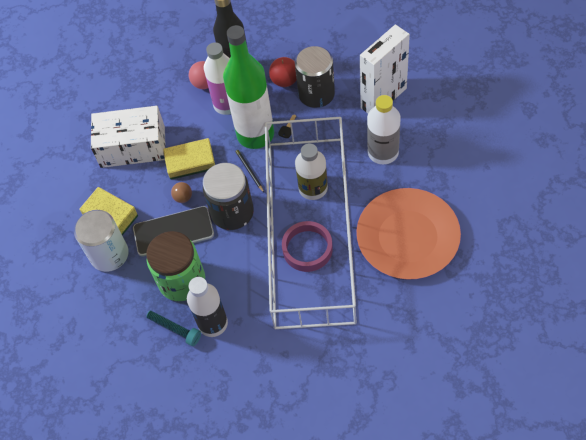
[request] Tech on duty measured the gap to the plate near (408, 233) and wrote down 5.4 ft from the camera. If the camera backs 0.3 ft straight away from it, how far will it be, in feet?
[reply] 5.7 ft
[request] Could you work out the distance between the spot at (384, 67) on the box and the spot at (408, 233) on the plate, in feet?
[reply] 1 ft
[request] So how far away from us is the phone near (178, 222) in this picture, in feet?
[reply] 5.5 ft
